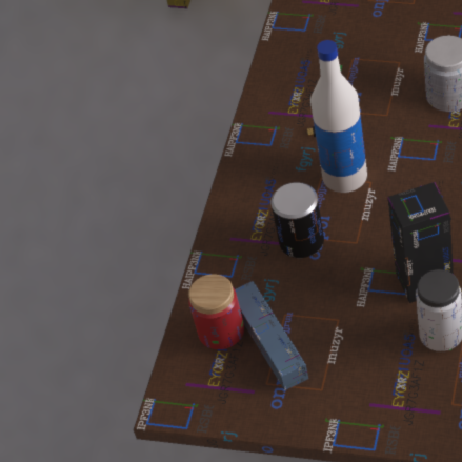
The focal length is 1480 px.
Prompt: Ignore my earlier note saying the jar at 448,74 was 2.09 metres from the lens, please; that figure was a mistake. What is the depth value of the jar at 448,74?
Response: It's roughly 2.51 metres from the lens.

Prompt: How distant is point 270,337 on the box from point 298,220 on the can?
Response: Estimated: 0.19 metres.

